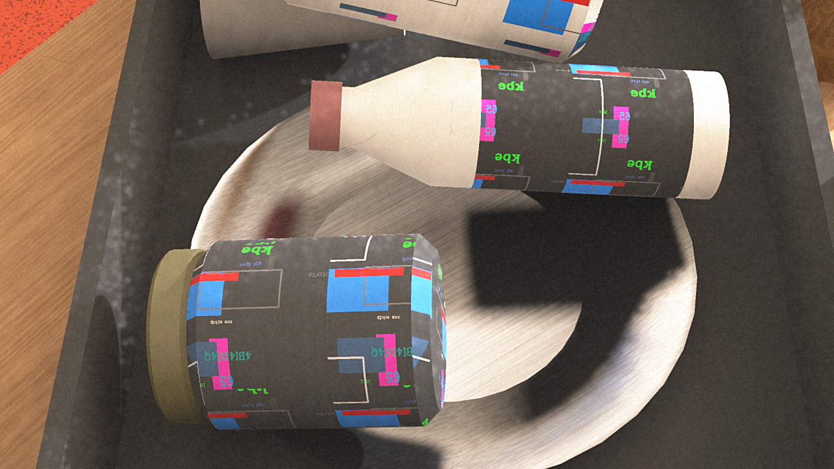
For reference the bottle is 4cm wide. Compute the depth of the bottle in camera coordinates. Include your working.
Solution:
True span ~ 4.0 cm (as stated)
Endpoints: (515, 189), (522, 61)
Span in the image = sqrt((522 - 515)**2 + (189 - 61)**2) = 128 px
Focal length ~ 1370 px
Distance = focal length * true span / span in the image = 1370 * 4.0 / 128 = 42.8 cm
